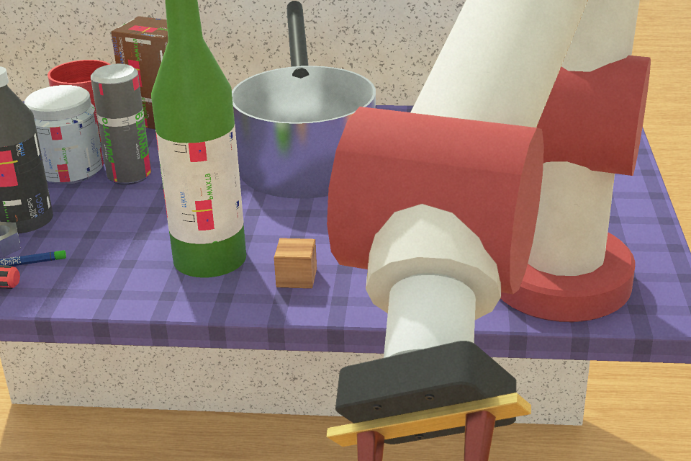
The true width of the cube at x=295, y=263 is 0.041 m.
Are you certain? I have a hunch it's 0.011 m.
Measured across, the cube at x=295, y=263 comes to 0.041 m.
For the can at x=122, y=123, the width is 0.052 m.
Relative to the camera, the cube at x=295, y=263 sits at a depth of 0.994 m.
